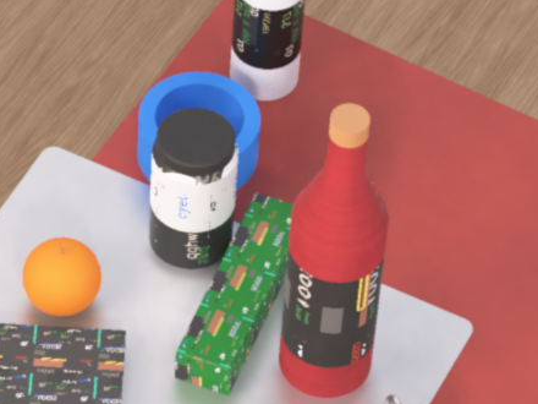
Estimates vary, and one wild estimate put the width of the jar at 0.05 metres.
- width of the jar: 0.07 metres
